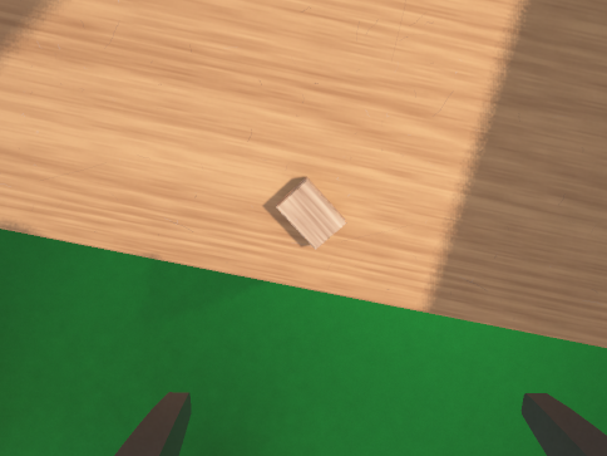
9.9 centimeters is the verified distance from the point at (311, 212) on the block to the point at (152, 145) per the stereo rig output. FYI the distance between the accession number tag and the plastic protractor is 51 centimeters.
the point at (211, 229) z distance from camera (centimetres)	27
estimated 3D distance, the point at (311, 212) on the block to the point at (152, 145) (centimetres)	9.9
